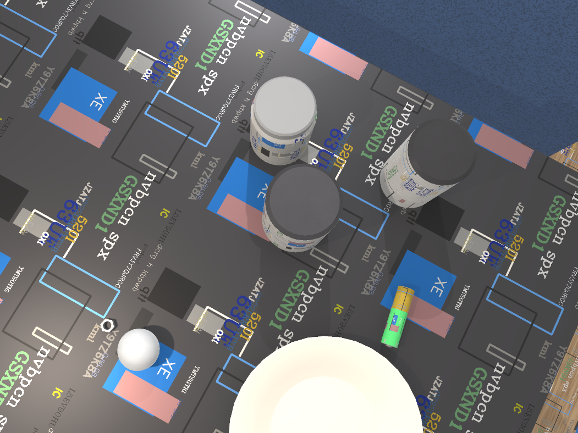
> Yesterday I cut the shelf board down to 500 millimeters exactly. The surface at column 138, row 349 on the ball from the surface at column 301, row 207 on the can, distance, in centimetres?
about 21.8 cm
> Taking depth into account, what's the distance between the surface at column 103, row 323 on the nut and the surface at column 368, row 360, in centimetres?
about 28.4 cm
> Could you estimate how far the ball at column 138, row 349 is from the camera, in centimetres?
about 55.8 cm
